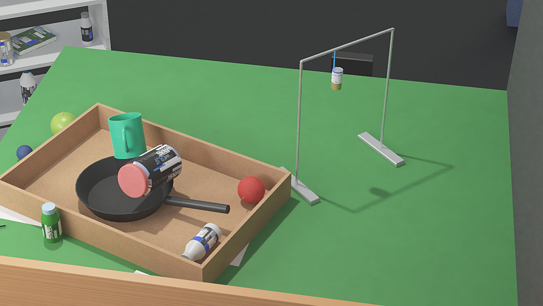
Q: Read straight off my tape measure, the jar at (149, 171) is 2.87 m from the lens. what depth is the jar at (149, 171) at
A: 2.87 m
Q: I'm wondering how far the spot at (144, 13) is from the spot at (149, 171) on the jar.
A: Approximately 3.47 m
